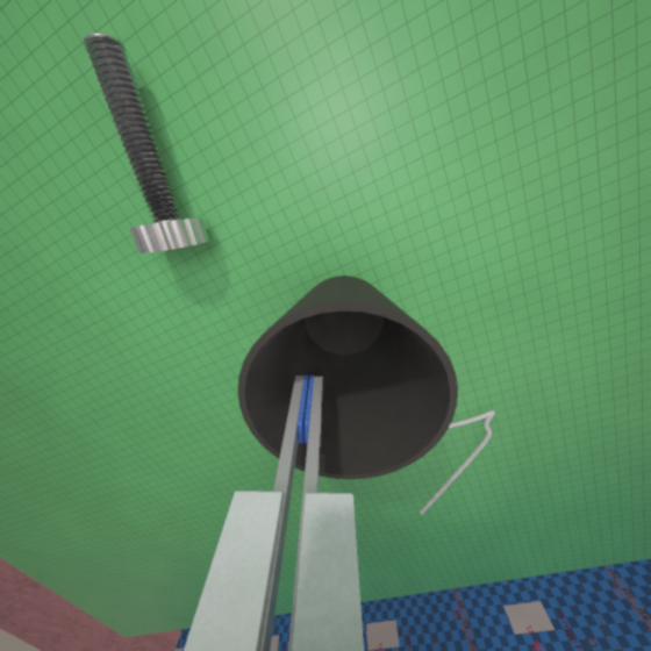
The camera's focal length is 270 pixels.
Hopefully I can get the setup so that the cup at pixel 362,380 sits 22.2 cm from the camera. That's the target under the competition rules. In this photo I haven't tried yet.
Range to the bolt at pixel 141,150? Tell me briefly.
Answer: That's 13.7 cm.
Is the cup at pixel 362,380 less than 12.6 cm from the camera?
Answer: No
